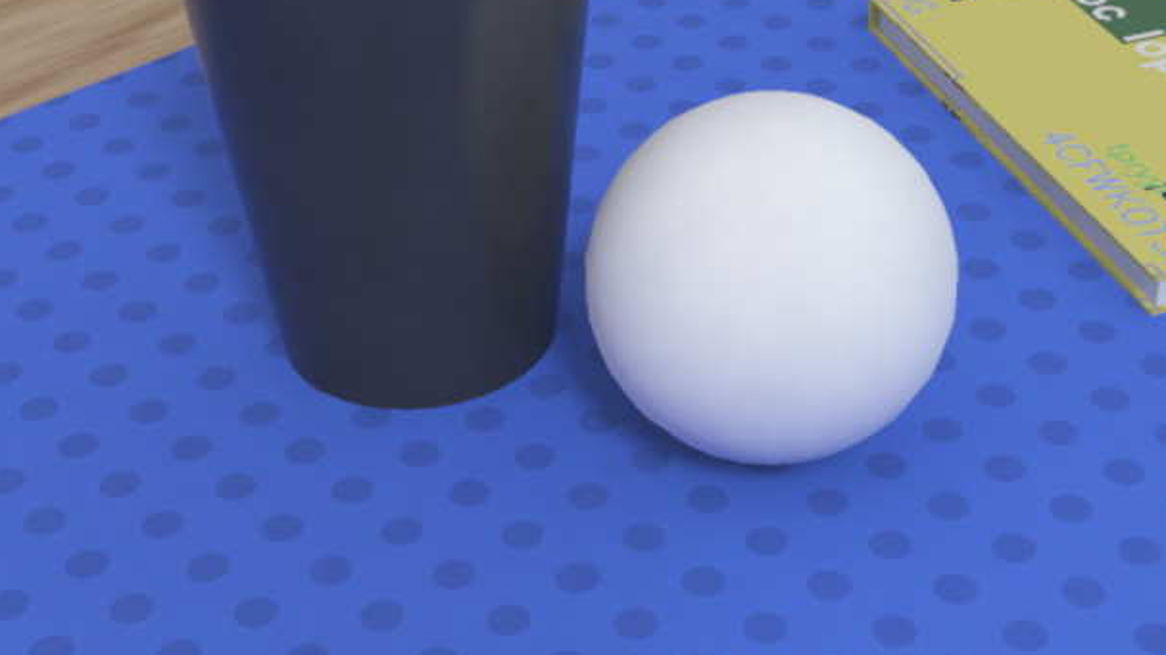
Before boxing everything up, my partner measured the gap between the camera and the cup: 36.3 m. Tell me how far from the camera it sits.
I think there's been a mix-up: it looks like 36.3 centimeters, not 36.3 m.
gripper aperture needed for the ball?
Roughly 6.4 centimeters
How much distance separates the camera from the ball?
Roughly 35.5 centimeters
